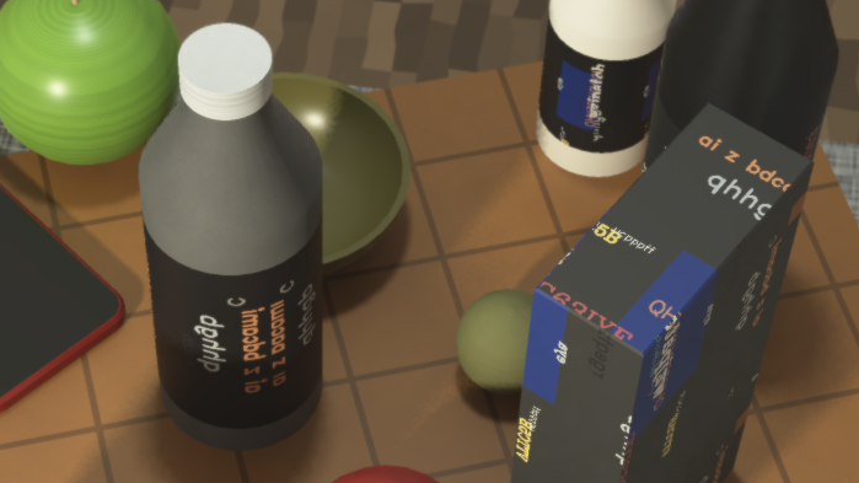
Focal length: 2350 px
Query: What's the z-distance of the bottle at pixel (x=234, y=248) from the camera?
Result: 30.8 inches.
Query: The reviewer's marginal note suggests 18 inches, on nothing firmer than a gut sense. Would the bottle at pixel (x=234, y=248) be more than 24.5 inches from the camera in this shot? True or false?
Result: True.
